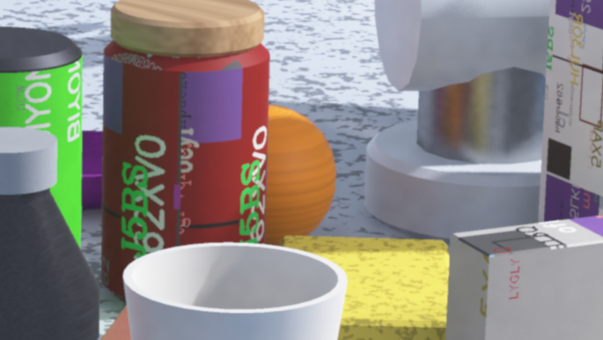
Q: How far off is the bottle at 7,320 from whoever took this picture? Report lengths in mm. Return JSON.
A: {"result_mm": 790}
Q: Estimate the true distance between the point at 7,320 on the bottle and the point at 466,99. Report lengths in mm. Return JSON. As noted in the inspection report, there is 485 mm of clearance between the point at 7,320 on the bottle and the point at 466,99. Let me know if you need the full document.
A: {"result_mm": 485}
